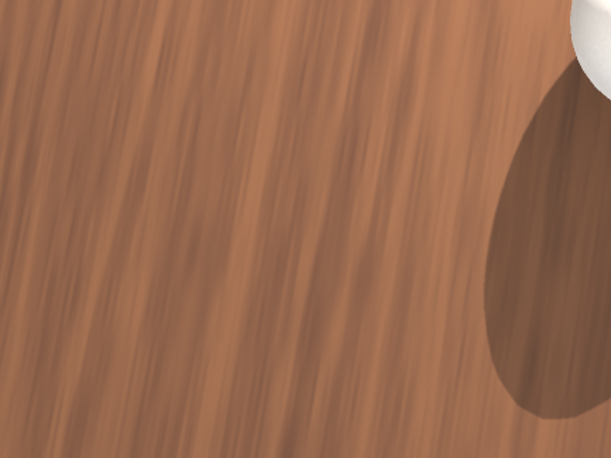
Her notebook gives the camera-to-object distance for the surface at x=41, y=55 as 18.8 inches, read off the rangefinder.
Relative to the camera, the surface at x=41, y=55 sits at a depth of 18.8 inches.
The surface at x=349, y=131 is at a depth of 18.5 inches.
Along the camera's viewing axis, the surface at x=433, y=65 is 18.6 inches out.
